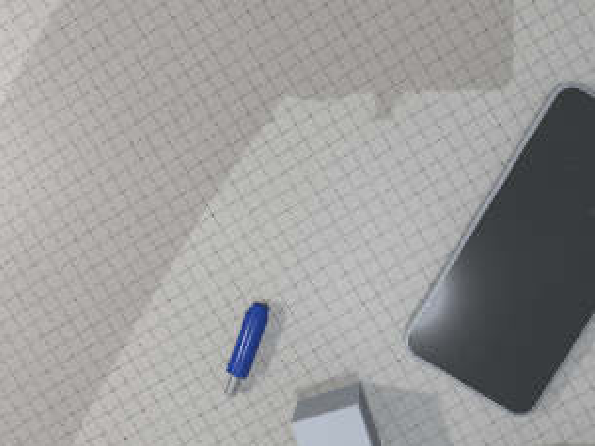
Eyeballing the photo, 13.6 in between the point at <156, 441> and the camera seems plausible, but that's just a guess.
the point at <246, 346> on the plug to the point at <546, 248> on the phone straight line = 5.8 in
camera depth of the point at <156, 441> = 16.5 in
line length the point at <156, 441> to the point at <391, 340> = 5 in
